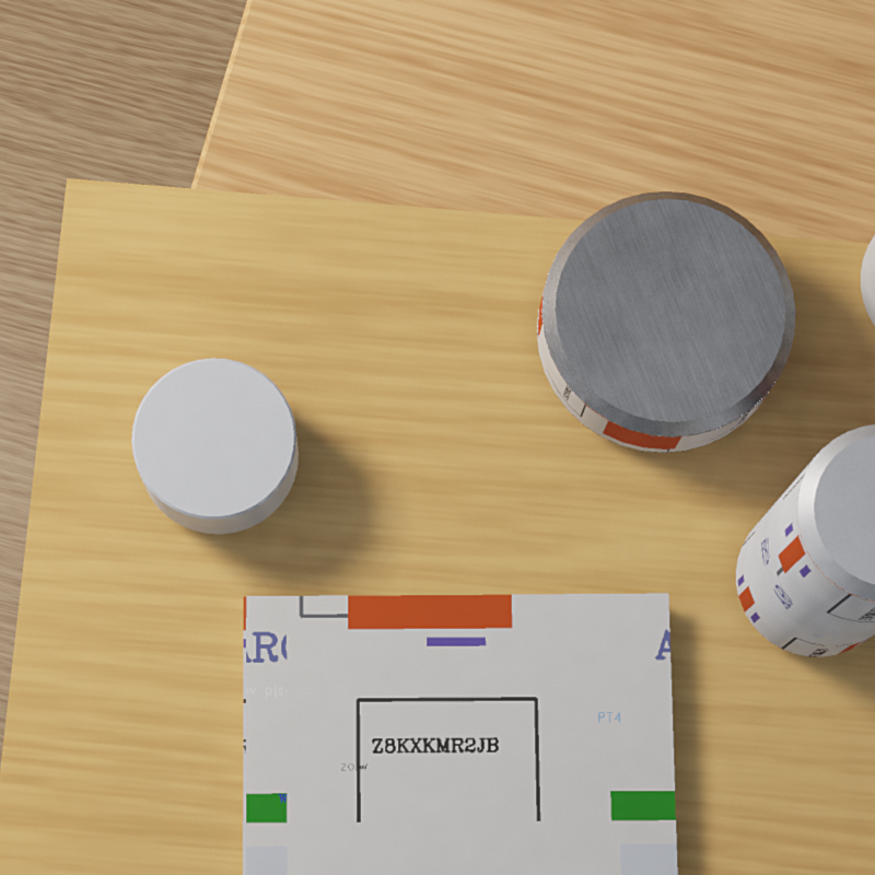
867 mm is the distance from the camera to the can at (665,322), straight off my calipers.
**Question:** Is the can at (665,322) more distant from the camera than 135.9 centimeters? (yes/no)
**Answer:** no

